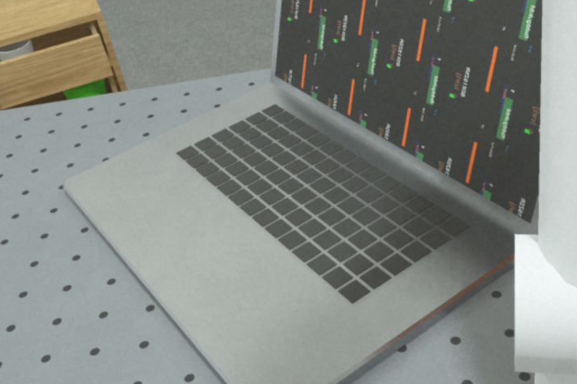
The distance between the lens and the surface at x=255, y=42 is 92.9 inches.
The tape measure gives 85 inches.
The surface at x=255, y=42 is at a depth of 85 inches.
